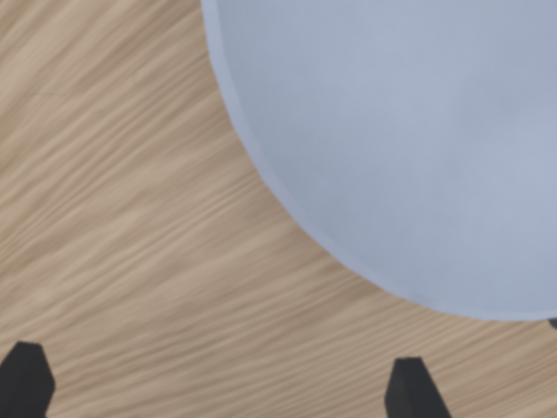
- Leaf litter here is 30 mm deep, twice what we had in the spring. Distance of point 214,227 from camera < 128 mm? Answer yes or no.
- No.
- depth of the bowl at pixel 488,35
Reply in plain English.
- Relative to the camera, the bowl at pixel 488,35 sits at a depth of 115 mm.
